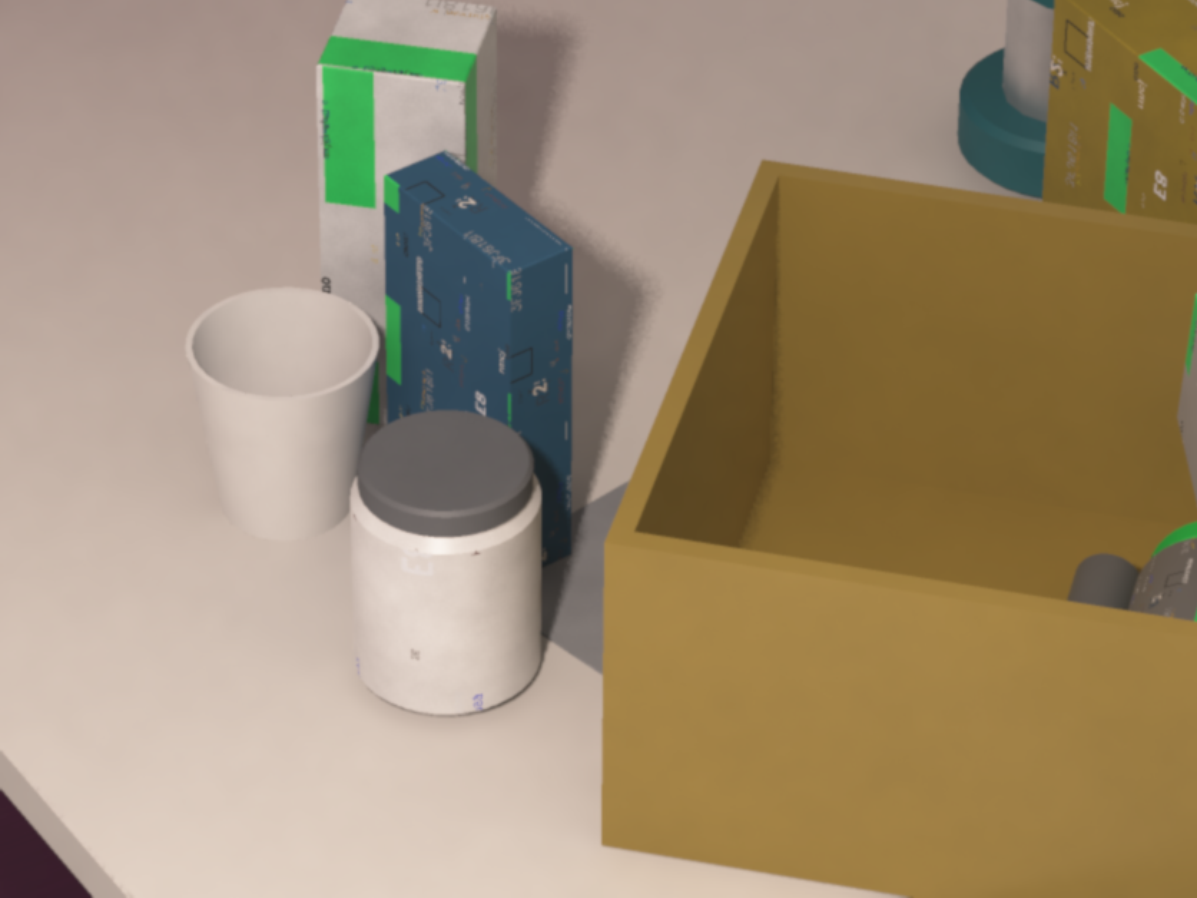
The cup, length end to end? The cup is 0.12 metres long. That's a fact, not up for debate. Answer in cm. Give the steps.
True size = 12.0 cm (from the question)
So the length is 12.0 cm.
